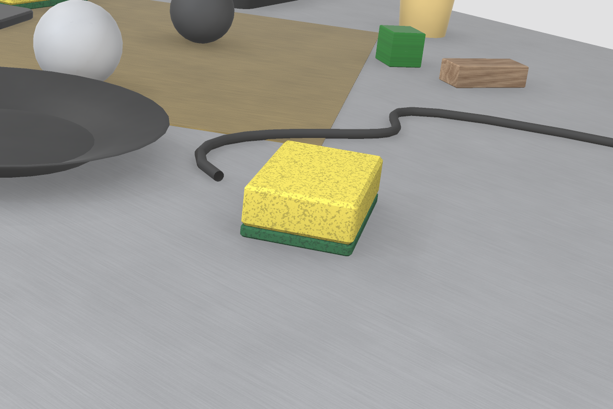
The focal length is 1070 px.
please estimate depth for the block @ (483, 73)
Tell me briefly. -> 36 inches, roughly.
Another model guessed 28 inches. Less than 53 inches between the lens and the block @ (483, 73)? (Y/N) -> Y.
